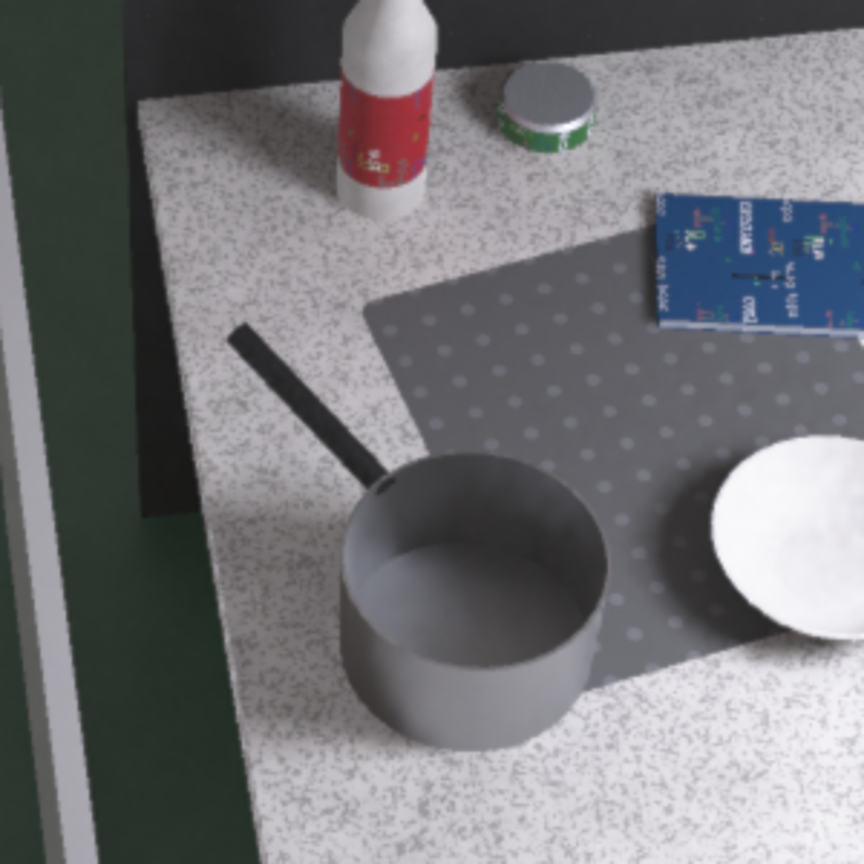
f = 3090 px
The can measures 0.08m across.
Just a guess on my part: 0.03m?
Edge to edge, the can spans 0.08m.
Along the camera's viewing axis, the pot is 2.4m out.
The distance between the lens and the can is 2.66m.
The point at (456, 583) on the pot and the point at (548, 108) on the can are 0.49m apart.
